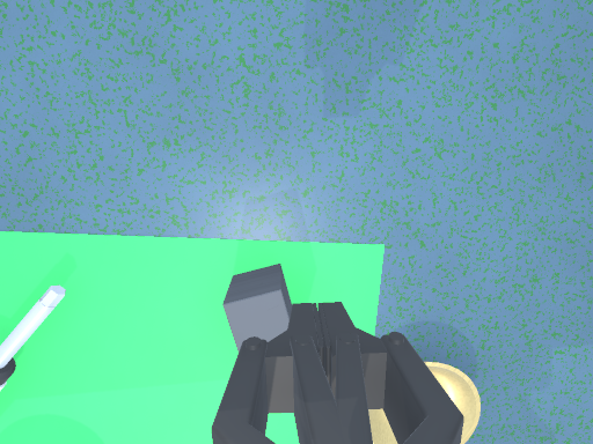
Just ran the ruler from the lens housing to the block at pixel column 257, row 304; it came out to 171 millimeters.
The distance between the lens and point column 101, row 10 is 175 millimeters.
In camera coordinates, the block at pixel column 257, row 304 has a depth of 171 millimeters.
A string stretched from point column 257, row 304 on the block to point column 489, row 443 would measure 221 millimeters.
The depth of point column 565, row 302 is 228 millimeters.
